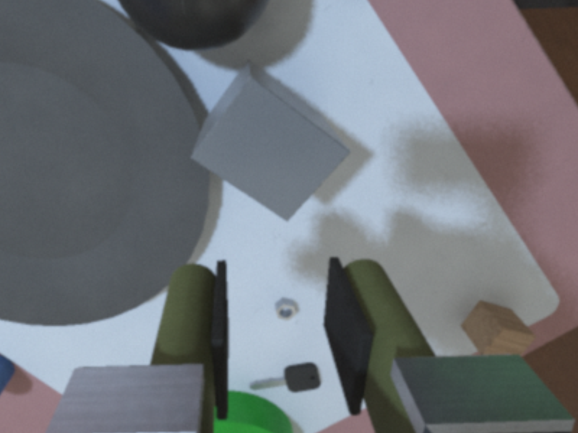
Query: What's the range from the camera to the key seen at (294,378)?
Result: 29.6 centimeters.
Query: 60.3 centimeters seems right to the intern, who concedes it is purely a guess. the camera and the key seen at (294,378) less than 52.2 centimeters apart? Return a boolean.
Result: True
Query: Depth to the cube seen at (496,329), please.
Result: 26.1 centimeters.
